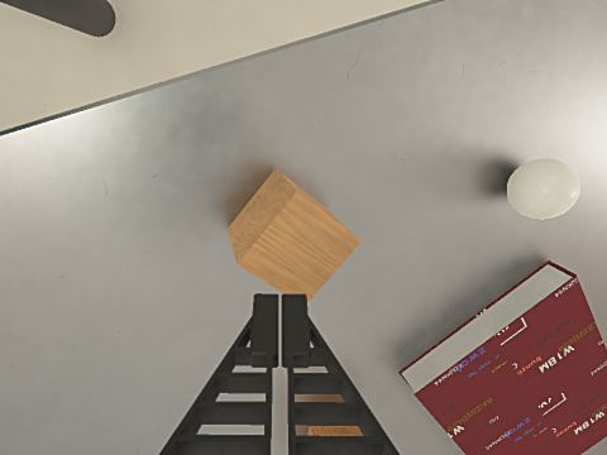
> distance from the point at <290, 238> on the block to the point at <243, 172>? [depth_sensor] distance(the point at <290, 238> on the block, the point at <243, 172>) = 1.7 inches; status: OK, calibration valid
1.7 inches
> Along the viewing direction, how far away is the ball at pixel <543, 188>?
7.7 inches
